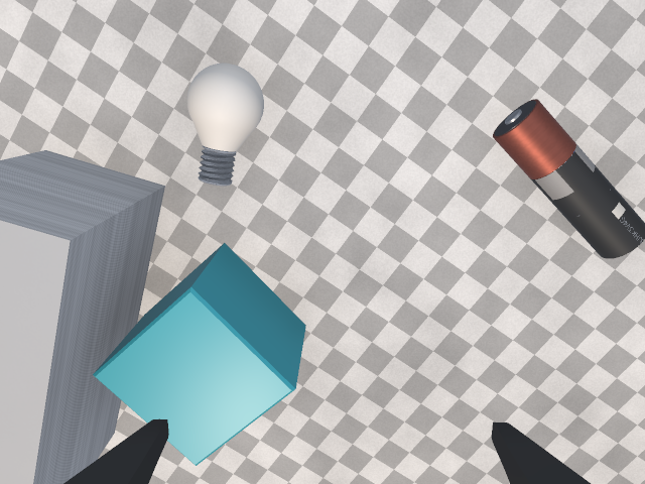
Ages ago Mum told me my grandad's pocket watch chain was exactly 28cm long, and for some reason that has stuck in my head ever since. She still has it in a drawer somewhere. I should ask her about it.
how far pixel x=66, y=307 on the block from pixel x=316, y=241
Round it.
11cm

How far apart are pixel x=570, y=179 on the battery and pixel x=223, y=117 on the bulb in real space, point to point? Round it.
13cm

